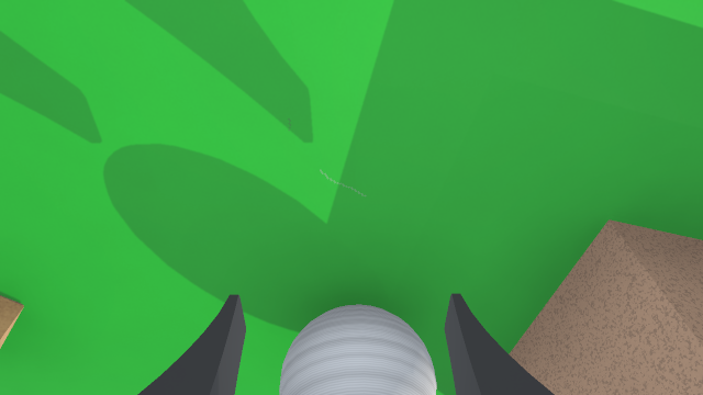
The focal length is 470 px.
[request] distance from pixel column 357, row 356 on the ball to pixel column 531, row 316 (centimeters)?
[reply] 8.5cm
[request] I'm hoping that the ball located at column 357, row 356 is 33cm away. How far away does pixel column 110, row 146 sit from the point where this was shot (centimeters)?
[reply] 14.4cm
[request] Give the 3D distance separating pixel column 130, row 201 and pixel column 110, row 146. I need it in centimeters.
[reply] 2.1cm
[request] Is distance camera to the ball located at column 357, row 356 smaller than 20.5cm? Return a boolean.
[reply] True
